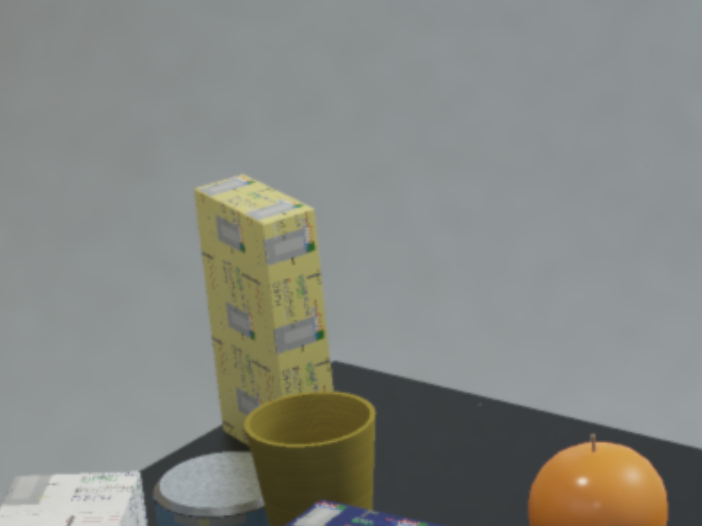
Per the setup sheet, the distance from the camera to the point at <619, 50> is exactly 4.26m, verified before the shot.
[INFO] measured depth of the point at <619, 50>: 4.26m.
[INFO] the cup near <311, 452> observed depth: 1.32m.
